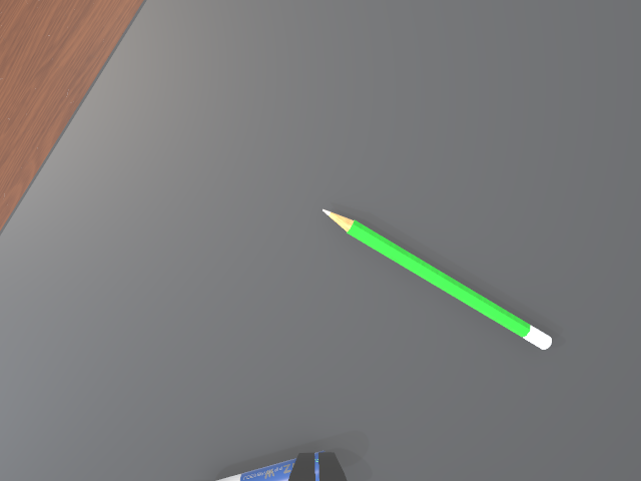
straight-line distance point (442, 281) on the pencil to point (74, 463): 21.8 centimeters
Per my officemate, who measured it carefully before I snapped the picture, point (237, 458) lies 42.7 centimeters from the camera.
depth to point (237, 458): 42.7 centimeters
